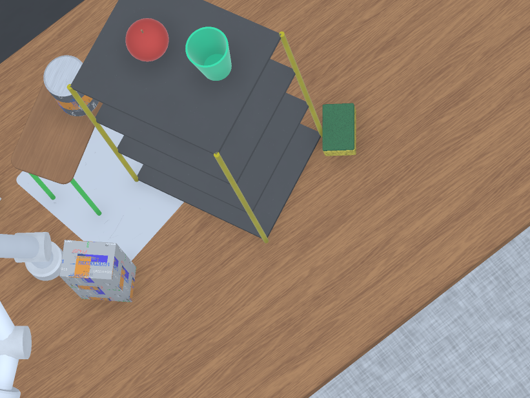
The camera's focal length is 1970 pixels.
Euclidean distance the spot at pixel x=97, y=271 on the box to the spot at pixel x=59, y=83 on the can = 0.34 m
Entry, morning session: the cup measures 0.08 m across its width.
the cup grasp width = 0.08 m
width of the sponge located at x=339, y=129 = 0.06 m
